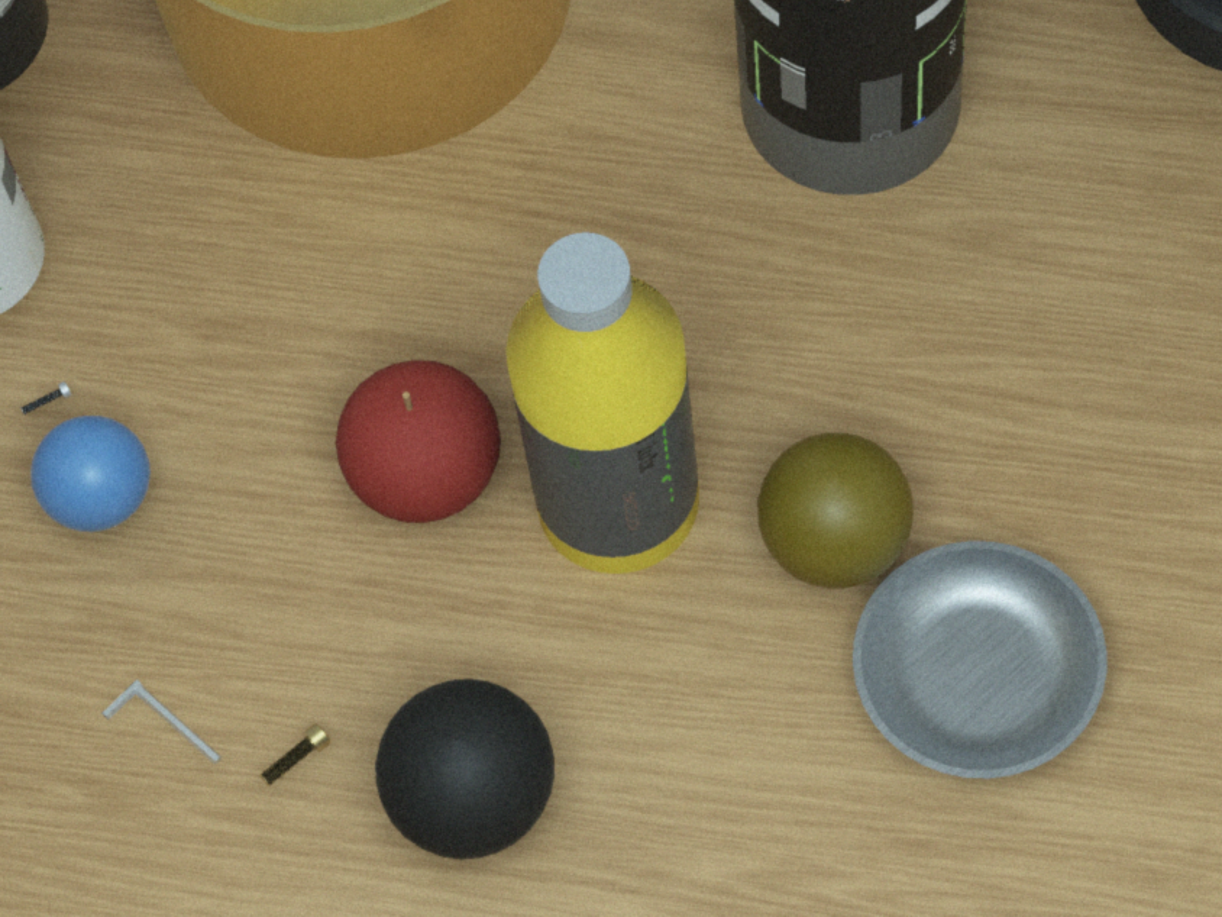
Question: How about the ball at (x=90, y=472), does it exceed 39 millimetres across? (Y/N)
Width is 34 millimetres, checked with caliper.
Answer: N

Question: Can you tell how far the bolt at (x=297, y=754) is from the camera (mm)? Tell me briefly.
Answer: Relative to the camera, the bolt at (x=297, y=754) sits at a depth of 944 millimetres.

